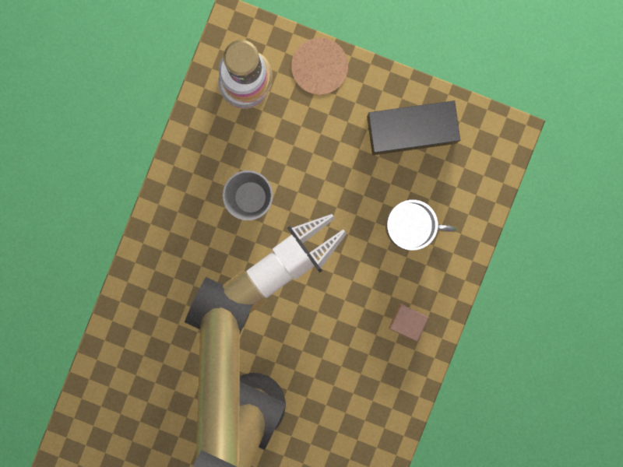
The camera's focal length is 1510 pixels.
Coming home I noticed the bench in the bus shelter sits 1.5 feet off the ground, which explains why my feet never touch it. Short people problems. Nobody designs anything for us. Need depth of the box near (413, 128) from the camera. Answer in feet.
8.1
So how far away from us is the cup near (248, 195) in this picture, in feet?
8.3
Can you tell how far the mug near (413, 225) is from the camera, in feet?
8.3
